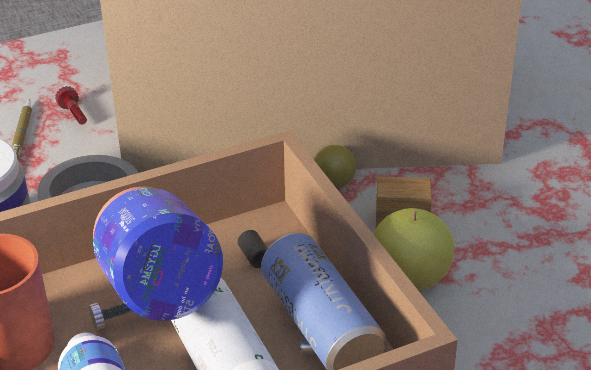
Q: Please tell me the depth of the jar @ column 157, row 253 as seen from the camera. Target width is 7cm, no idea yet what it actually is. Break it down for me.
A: Physical span ≈ 8.2 cm
Edges: (112, 285), (200, 219)
Span in the image = √((200 − 112)² + (285 − 219)²) = 110 px
Focal length ≈ 1130 px
Depth = focal length × physical span ÷ span in the image = 1130 × 8.2 ÷ 110 = 84.2 cm
